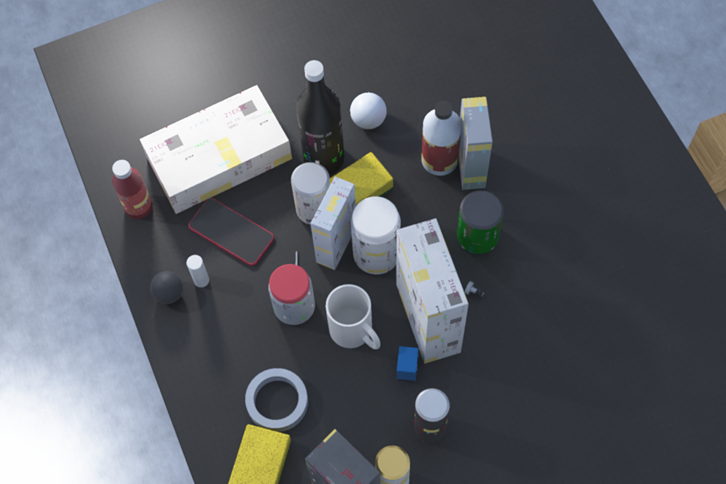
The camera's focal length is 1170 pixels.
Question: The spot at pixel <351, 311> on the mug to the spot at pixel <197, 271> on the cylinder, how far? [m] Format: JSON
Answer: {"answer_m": 0.27}

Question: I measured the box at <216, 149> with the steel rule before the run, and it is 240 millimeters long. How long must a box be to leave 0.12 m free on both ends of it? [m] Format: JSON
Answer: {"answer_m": 0.48}

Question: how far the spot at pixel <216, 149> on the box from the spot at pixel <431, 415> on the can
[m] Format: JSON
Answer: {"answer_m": 0.64}

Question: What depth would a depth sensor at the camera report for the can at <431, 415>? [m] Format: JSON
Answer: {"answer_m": 1.83}

